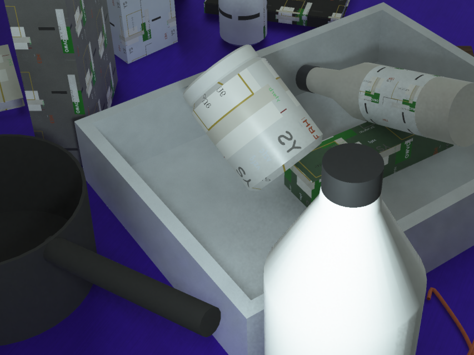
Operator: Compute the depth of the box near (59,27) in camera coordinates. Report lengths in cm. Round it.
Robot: 78 centimetres
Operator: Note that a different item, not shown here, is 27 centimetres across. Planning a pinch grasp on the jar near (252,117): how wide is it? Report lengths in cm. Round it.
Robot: 11 centimetres
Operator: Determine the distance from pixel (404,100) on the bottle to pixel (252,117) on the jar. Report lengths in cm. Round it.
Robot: 15 centimetres
